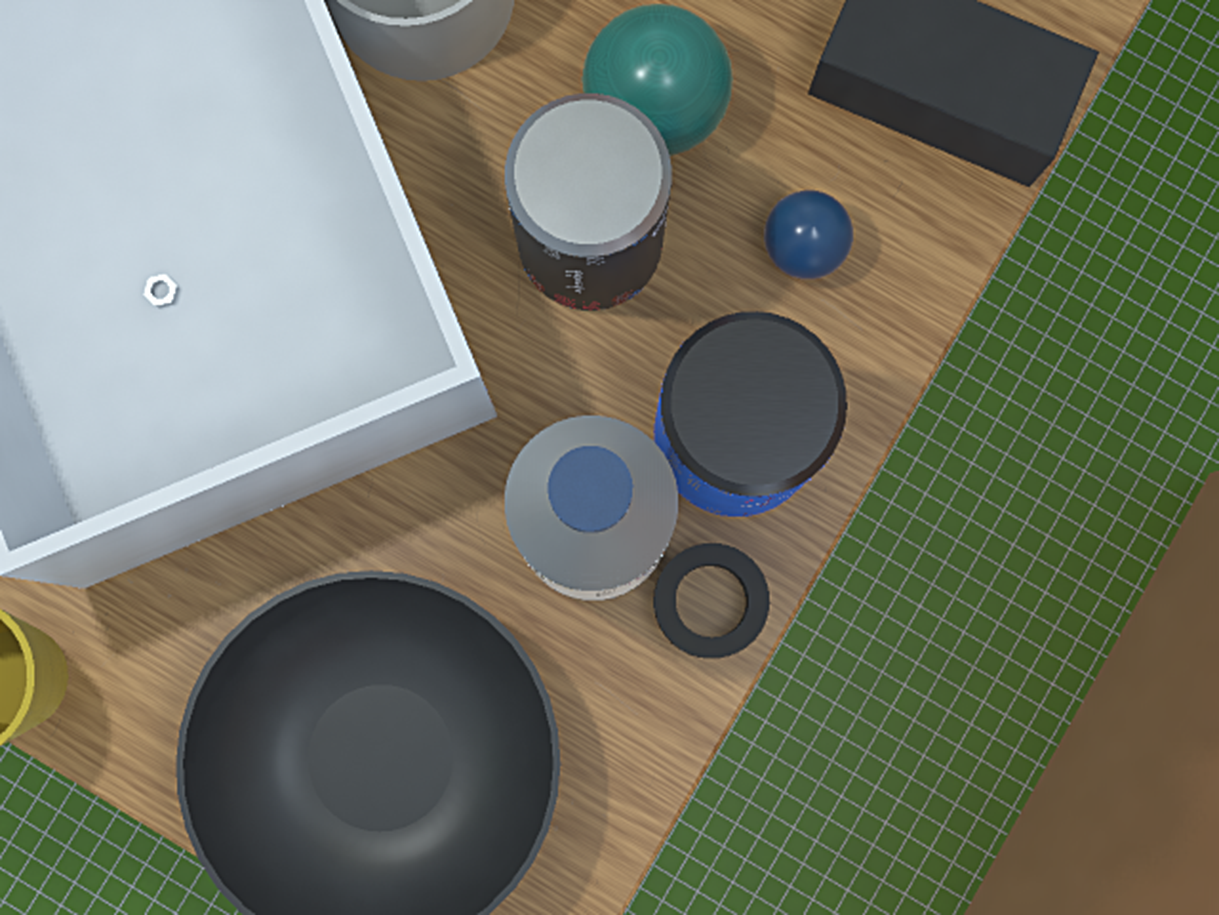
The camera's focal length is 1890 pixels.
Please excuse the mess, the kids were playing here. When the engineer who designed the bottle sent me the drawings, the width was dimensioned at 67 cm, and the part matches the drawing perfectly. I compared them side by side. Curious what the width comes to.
67 cm can't be right. It looks like about 67 millimetres.

